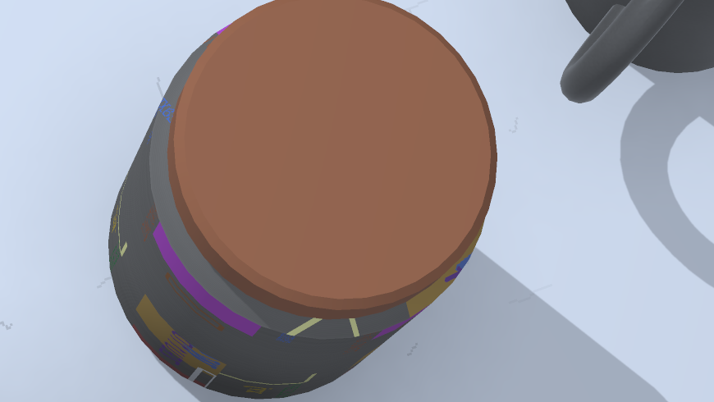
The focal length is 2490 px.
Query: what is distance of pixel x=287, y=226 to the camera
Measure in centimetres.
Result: Around 53 centimeters.
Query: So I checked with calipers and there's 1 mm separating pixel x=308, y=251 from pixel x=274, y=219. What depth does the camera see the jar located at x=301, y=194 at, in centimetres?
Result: 53.2 centimeters.
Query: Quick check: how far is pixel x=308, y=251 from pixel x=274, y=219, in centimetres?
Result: It looks closer to 1 centimeter, so I'd double-check that 1 mm.
